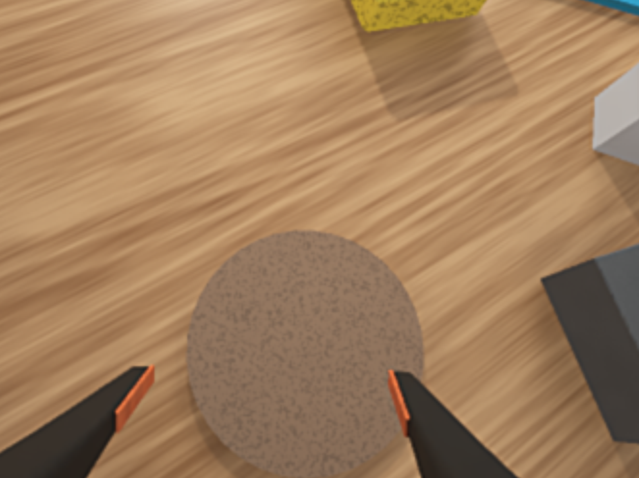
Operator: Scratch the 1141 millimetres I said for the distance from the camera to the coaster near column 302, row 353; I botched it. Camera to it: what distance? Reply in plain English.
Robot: The depth is 199 millimetres.
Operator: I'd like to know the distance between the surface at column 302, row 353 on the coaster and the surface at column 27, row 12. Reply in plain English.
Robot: That's roughly 190 millimetres.
